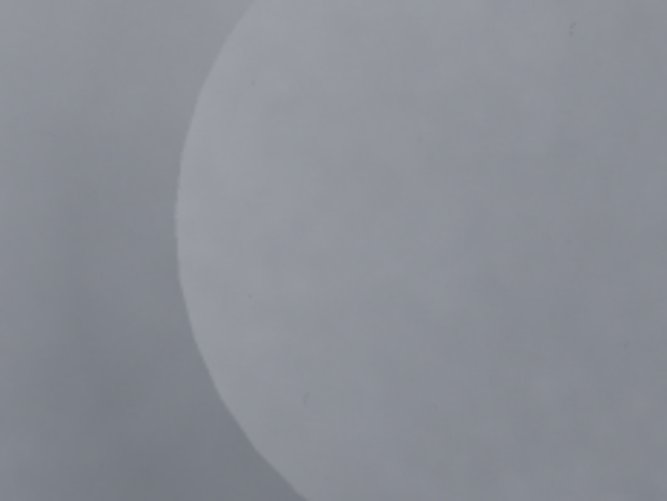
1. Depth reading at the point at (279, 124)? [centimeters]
24.4 cm
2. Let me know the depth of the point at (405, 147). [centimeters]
24.3 cm
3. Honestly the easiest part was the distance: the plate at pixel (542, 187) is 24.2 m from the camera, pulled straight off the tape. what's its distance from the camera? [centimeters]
That 24.2 m doesn't fit this picture. I'd estimate 24.2 cm.
